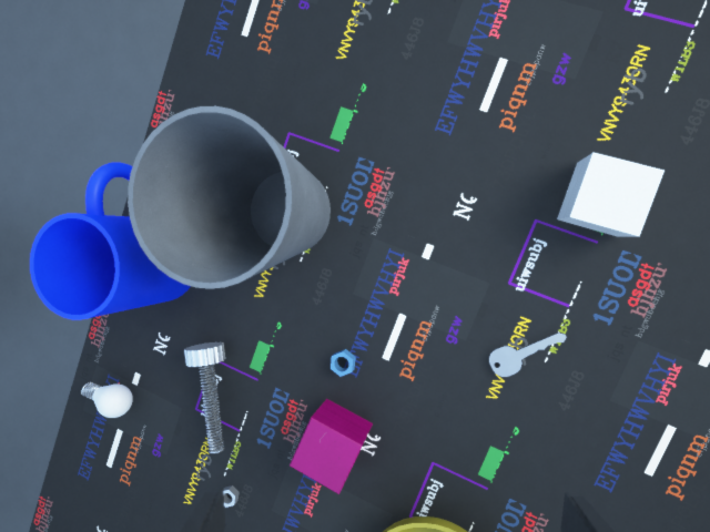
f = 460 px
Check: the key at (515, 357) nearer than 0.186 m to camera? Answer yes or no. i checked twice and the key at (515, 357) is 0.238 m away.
No

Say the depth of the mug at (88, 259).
~0.258 m

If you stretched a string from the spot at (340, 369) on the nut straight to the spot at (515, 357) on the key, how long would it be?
~0.093 m

